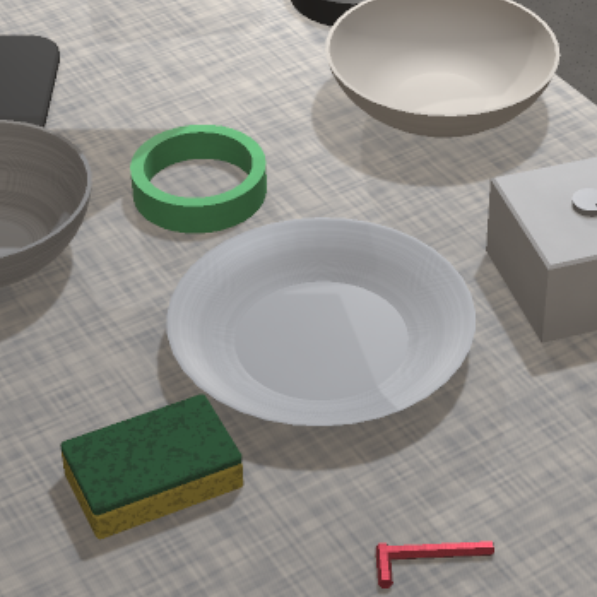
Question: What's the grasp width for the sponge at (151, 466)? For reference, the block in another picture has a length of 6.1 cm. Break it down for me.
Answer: Distance ≈ 99.8 cm
Endpoints: (135, 416), (170, 512)
Size in the image = √((170 - 135)² + (512 - 416)²) = 102 px
Focal length ≈ 1740 px
True size = distance × size in the image / focal length = 99.8 × 102 / 1740 = 5.9 cm
